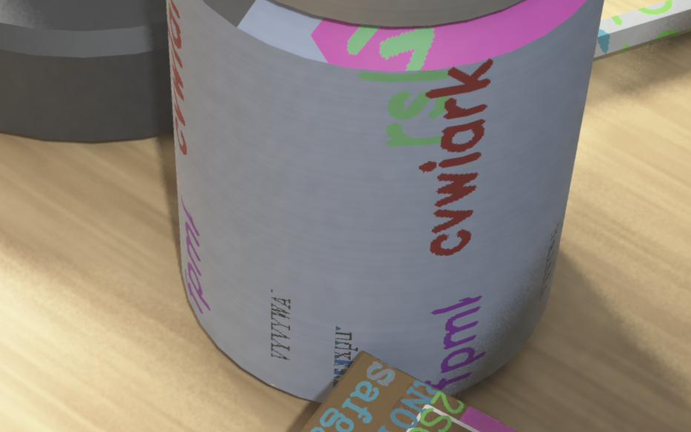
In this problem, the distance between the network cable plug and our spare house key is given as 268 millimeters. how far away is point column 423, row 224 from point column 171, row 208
Point column 171, row 208 and point column 423, row 224 are 99 millimeters apart.
